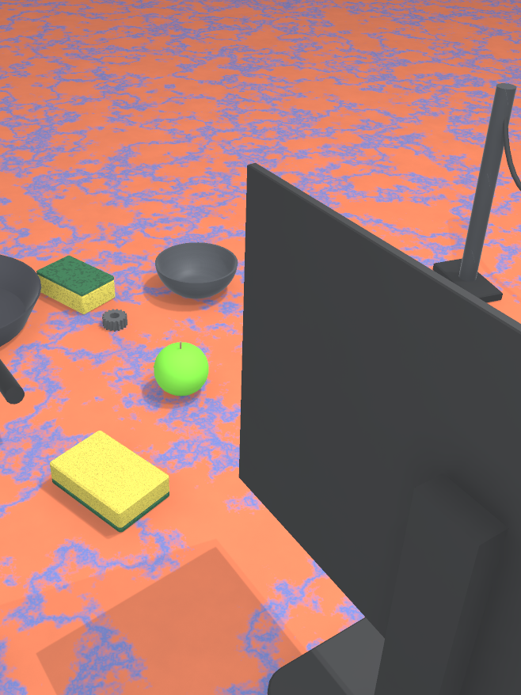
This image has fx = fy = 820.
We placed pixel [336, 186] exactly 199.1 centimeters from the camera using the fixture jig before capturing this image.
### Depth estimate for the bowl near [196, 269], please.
It's 161 centimeters away.

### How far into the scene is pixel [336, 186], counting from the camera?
That's given as 199.1 centimeters.

